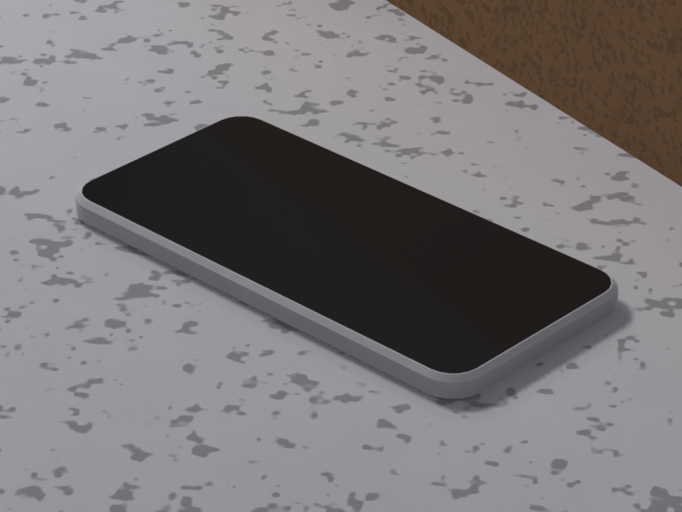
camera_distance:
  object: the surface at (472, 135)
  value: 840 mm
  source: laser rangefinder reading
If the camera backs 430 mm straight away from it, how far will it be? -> 1270 mm
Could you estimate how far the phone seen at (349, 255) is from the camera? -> 760 mm
